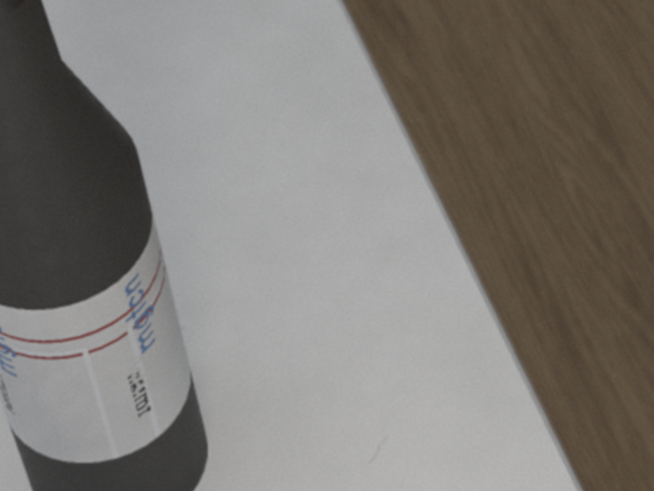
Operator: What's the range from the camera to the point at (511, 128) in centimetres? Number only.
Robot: 209.2
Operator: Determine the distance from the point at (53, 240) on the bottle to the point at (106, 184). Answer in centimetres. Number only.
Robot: 2.1
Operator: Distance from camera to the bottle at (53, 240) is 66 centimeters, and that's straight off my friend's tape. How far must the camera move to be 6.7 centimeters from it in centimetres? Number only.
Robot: 59.3
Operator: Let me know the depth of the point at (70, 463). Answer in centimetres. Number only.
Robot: 73.8
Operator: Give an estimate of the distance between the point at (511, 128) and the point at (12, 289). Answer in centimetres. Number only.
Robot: 145.2
